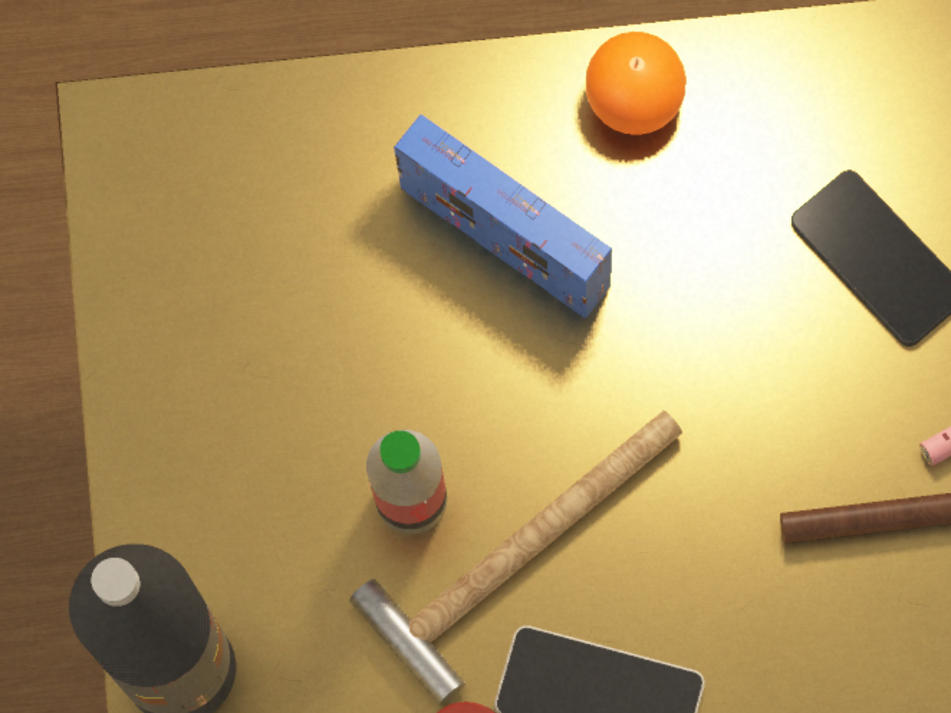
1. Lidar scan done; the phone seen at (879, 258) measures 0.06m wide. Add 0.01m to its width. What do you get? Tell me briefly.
It works out to 0.07m.
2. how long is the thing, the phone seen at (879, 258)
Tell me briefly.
Along its longest axis, the phone seen at (879, 258) measures 0.12m.
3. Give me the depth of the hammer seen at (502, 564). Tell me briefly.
The distance between the lens and the hammer seen at (502, 564) is 1.78m.
